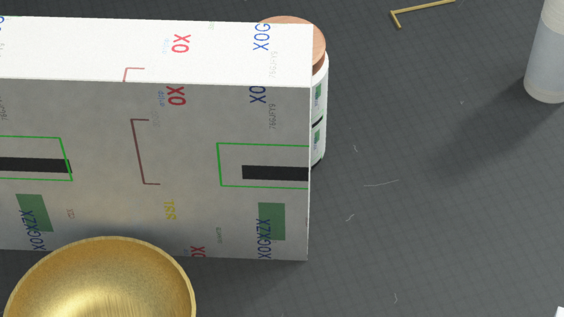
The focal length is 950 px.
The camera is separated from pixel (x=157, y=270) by 695 mm.
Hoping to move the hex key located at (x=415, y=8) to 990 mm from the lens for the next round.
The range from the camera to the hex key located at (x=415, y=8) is 902 mm.
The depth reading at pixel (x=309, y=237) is 738 mm.
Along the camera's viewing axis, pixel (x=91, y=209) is 686 mm out.
